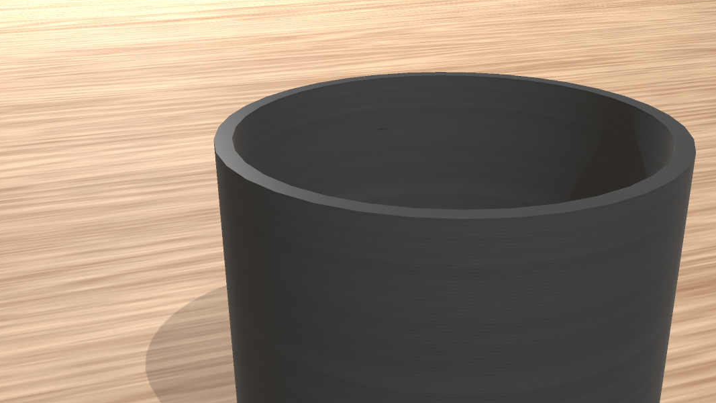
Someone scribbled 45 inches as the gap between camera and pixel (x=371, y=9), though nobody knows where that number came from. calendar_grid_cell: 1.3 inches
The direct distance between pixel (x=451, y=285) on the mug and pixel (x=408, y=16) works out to 24 inches.
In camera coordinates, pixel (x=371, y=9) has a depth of 29 inches.
